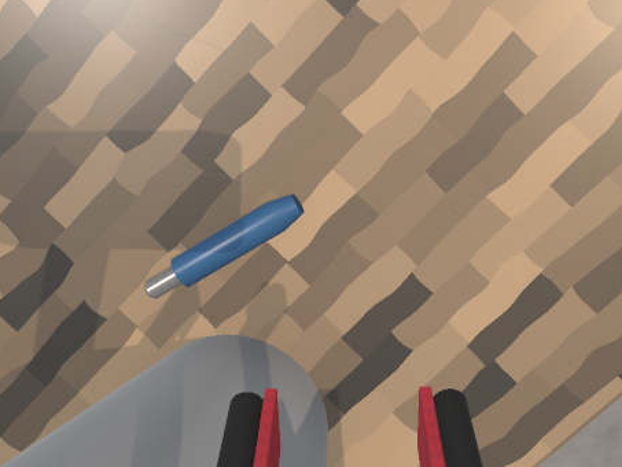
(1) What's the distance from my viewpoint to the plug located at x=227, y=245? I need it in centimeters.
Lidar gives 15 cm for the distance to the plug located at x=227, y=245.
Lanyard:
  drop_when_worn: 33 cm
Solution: 15 cm.
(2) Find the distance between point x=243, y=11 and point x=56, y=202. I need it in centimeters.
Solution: Around 6 cm.
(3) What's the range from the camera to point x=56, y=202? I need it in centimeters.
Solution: Around 16 cm.
